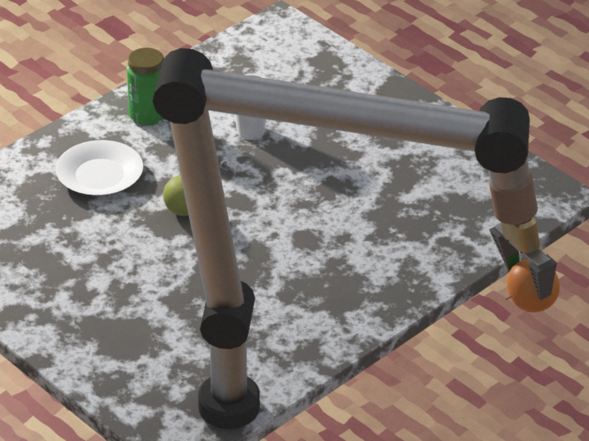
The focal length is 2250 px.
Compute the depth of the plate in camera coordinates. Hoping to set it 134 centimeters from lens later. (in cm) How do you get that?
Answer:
Actual size ≈ 14.2 cm
Endpoints: (56, 167), (142, 167)
Size in pixels = 142 − 56 = 86 px
Depth = focal length × actual size ÷ size in pixels = 2250 × 14.2 ÷ 86 = 371.5 cm
